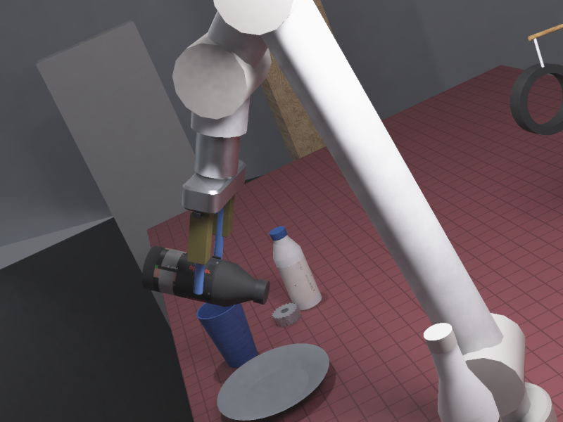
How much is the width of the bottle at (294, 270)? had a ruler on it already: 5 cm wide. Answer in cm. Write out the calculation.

True size ≈ 5.0 cm (given)
There's nothing to calculate: the width is 5.0 cm.
